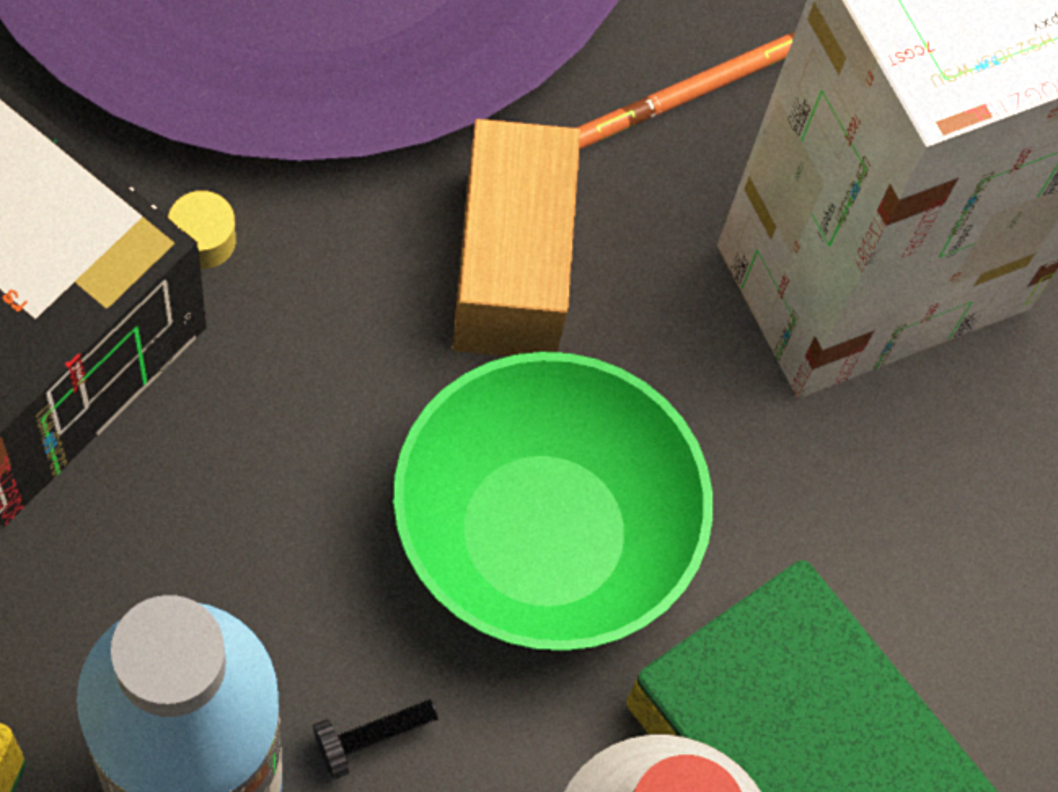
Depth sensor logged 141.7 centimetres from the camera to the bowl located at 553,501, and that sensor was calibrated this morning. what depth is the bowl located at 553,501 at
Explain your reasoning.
Distance from the camera ~ 141.7 cm (your figure)
There's nothing to calculate: the depth is 141.7 cm.
